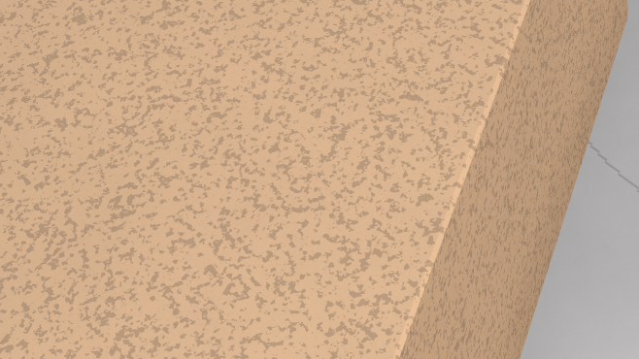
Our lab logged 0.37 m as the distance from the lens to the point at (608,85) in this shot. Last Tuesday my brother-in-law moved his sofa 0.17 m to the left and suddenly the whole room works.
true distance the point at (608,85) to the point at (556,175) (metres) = 0.05
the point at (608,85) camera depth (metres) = 0.37
